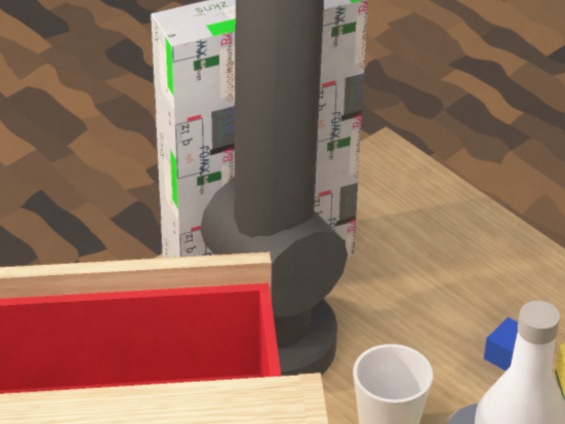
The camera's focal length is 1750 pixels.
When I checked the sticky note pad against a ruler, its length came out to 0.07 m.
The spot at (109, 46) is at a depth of 3.37 m.
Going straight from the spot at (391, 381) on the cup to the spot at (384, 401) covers 0.07 m.
